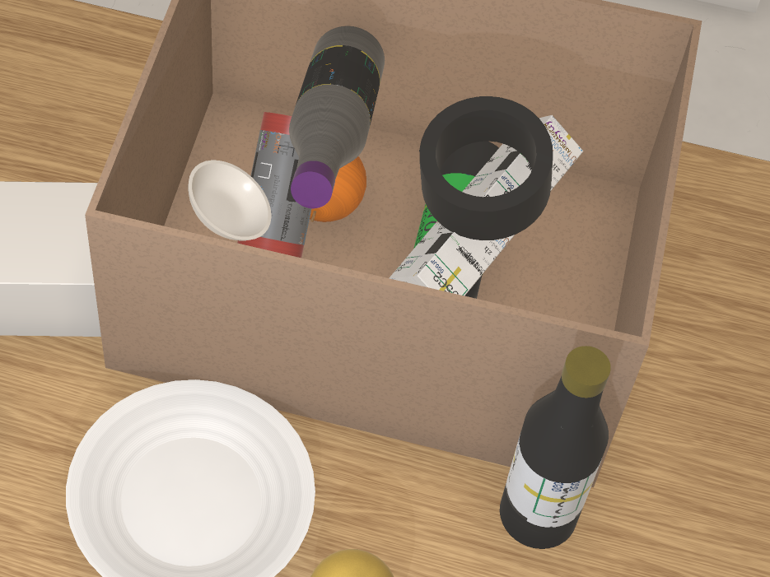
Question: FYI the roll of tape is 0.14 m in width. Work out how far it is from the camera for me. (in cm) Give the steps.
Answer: Real span = 14.0 cm (as stated)
Opposite edges: (420, 168), (552, 168)
Span in the image = 552 - 420 = 132 px
Focal length: about 1710 px
Depth = focal length * real span / span in the image = 1710 * 14.0 / 132 = 181.4 cm
